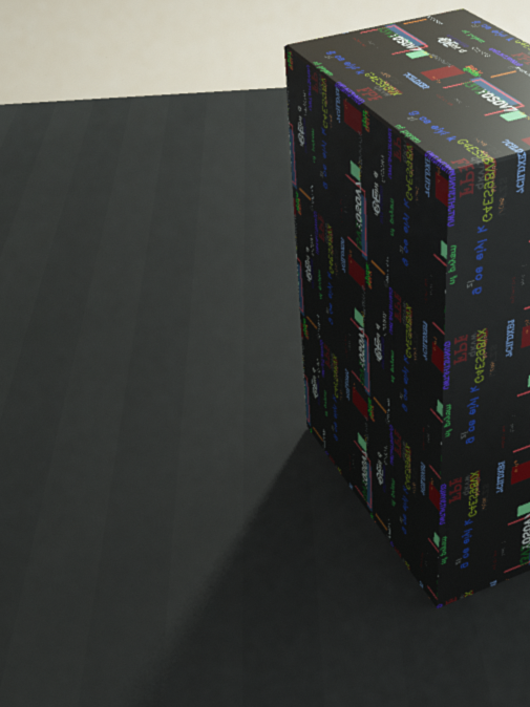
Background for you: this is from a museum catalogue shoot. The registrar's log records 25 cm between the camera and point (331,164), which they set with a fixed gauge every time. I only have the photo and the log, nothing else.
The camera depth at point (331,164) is 25 cm.
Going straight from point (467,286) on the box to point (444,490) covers 5.4 cm.
